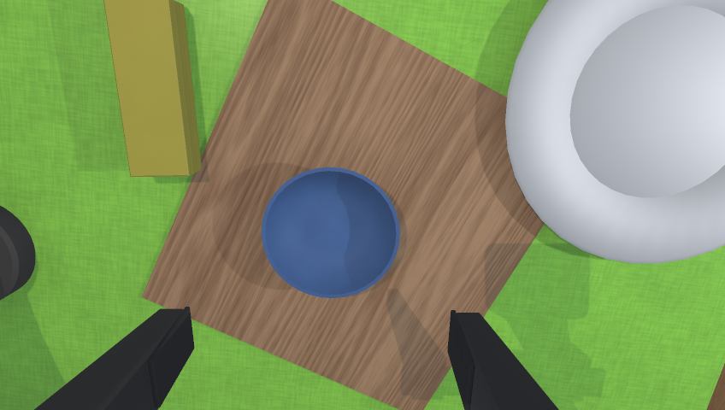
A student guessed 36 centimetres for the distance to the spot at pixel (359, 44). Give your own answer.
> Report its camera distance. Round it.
Around 34 centimetres
